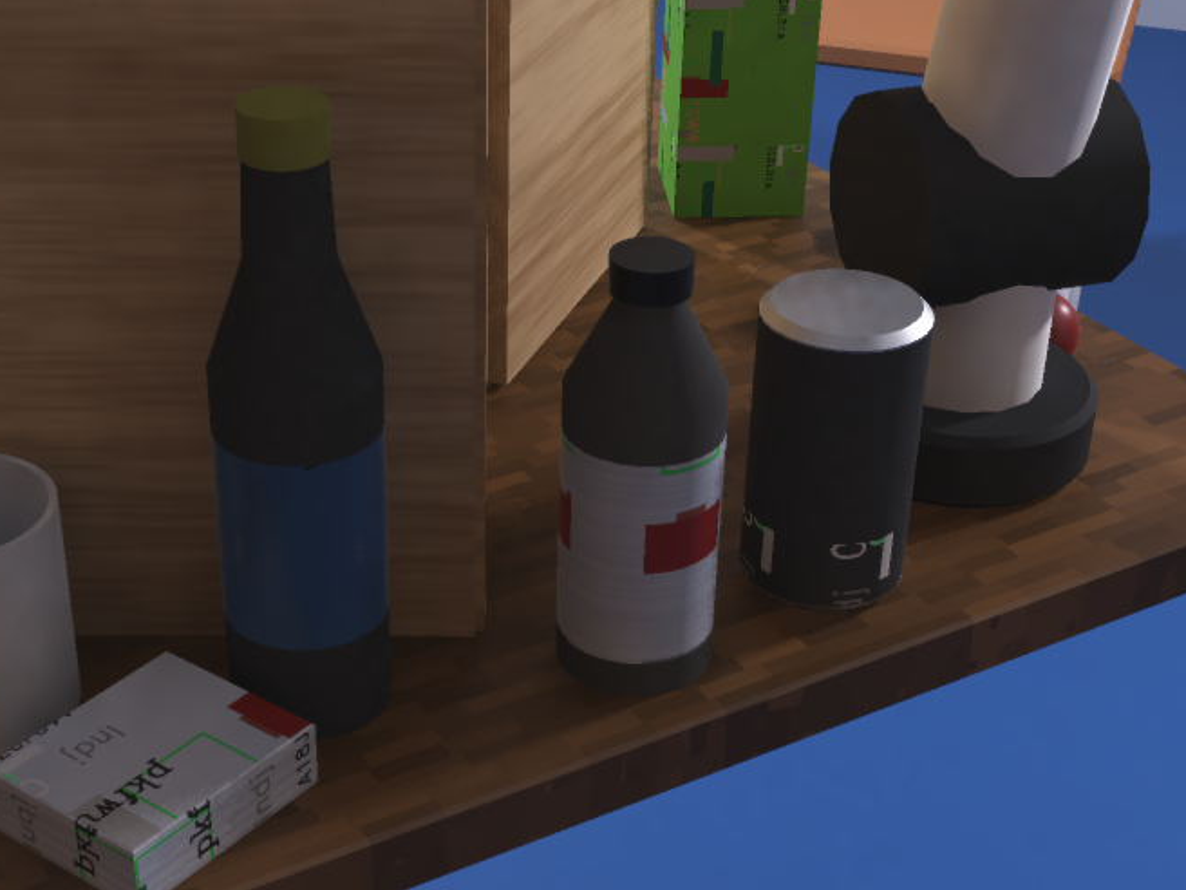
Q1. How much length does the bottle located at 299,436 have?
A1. 22.7 cm

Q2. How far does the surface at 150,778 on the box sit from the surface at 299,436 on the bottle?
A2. 12.5 cm

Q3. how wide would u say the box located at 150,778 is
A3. 9.1 cm

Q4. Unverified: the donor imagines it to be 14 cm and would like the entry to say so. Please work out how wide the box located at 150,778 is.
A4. 9.1 cm

